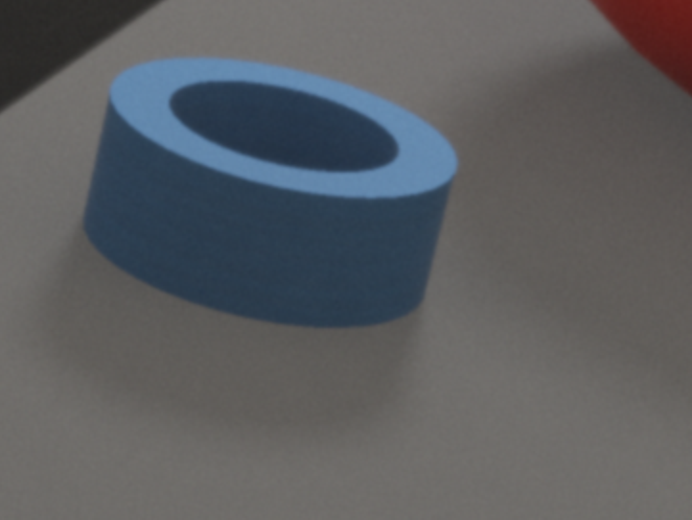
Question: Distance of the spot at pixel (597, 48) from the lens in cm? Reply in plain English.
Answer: About 72.4 cm from the camera.

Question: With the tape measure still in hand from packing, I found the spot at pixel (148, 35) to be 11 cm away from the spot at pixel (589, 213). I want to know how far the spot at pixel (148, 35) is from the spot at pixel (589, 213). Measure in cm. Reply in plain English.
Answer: Straight line: 11 cm.

